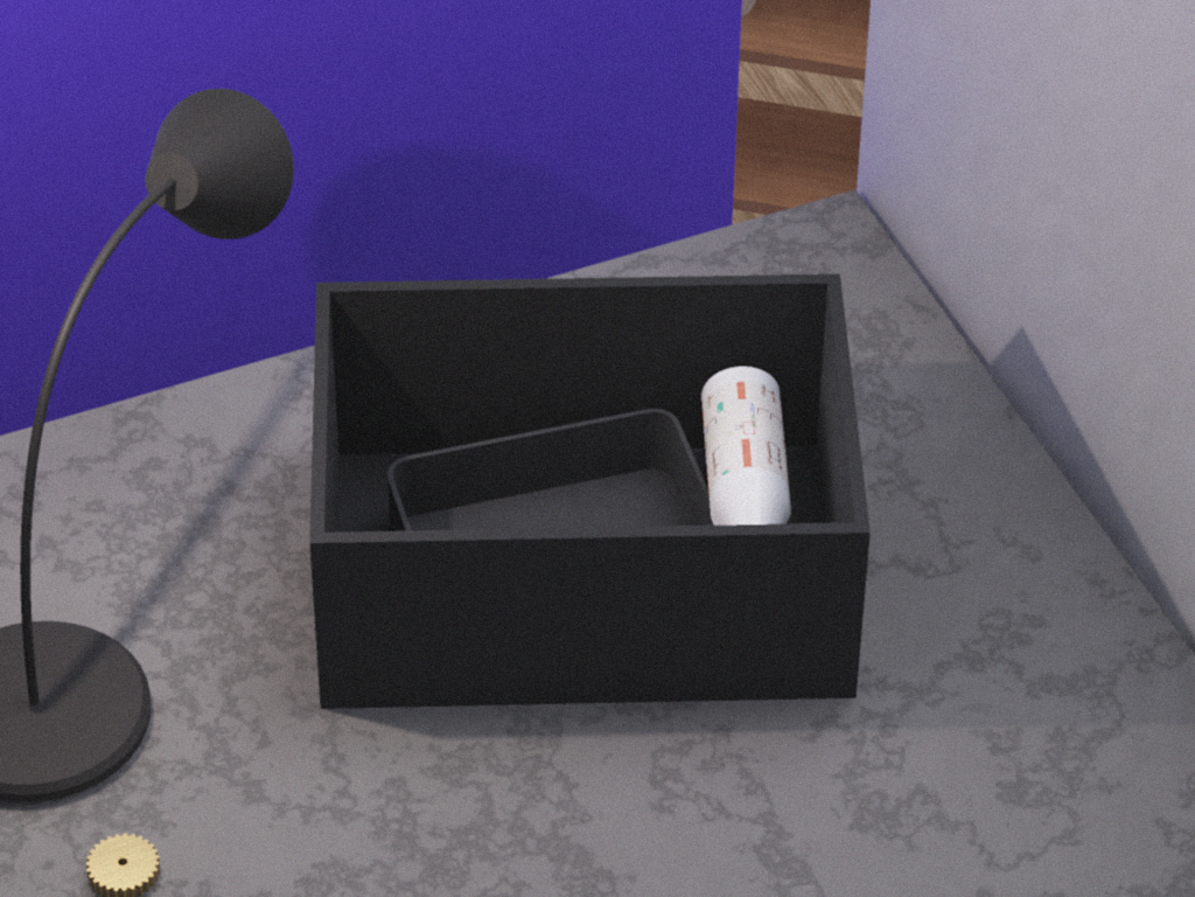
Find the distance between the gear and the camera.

259 centimetres

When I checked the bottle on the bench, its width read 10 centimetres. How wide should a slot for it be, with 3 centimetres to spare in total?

13 centimetres

